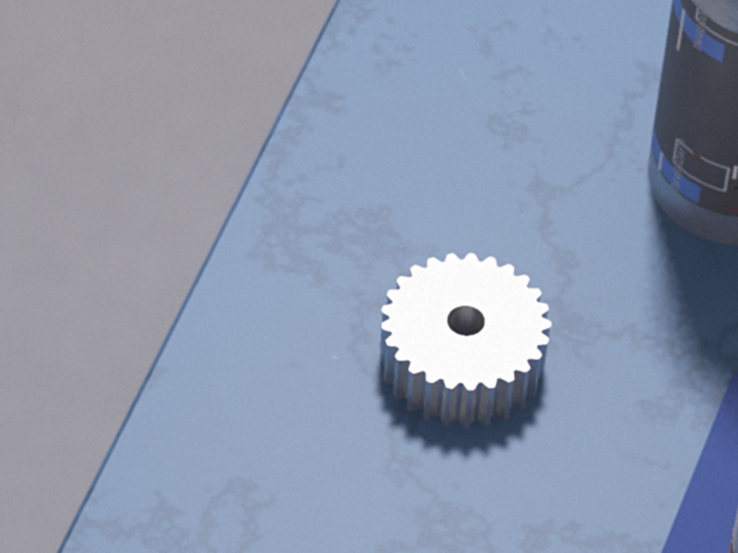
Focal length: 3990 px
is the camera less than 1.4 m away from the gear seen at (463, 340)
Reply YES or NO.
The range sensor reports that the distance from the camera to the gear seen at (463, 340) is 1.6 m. NO.
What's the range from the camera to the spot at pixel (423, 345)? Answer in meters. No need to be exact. 1.6 m from the camera.
